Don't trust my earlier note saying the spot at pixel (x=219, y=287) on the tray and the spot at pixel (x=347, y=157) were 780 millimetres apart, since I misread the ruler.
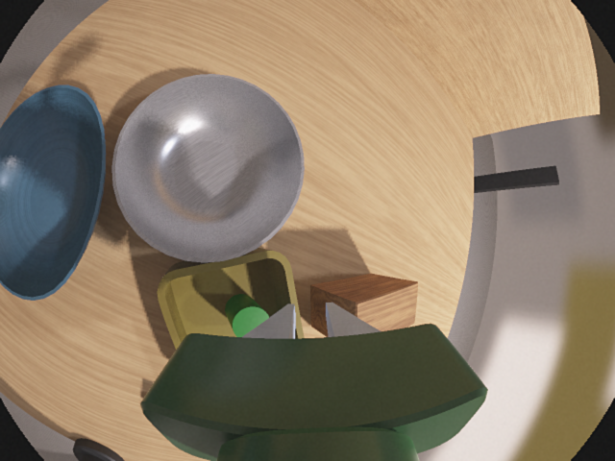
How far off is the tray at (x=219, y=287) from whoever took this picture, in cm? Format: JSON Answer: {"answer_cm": 20.1}
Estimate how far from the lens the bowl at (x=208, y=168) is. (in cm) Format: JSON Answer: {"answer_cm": 19.5}
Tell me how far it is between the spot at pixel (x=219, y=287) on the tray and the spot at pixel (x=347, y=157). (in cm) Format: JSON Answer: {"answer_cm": 22.9}
